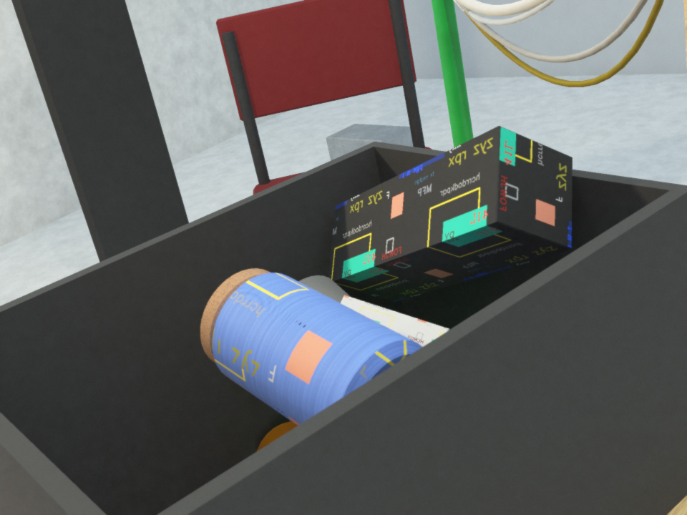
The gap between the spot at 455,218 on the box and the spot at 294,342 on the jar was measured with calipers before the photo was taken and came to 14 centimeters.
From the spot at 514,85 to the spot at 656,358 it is 375.7 centimeters.
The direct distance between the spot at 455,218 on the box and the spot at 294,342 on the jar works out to 14 centimeters.
